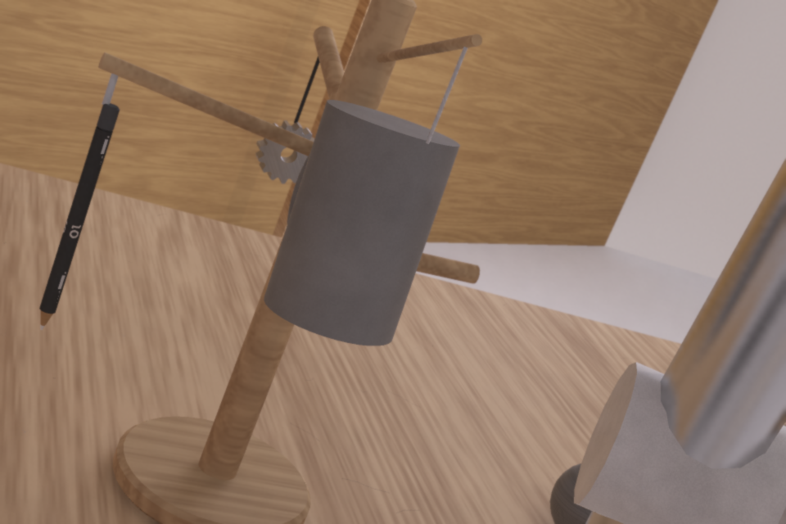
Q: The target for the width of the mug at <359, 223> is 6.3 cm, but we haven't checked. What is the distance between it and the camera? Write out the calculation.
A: Real size ≈ 6.6 cm
Edges: (290, 202), (423, 248)
Apparent size = √((423 - 290)² + (248 - 202)²) = 141 px
Focal length ≈ 1170 px
Depth = focal length × real size / apparent size = 1170 × 6.6 / 141 = 54.8 cm
